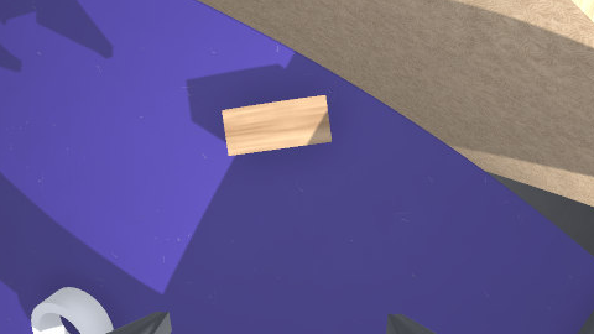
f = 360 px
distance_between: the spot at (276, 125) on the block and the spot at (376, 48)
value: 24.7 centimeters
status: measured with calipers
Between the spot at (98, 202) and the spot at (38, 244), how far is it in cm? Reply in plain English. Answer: I get 11 centimeters.
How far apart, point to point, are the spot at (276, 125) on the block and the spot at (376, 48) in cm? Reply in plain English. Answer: No need to estimate: it's 24.7 centimeters.
